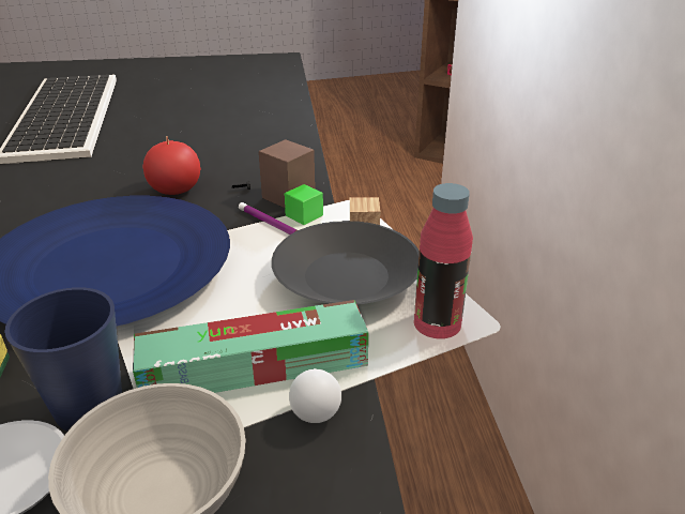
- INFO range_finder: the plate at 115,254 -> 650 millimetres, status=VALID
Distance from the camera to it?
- 650 millimetres
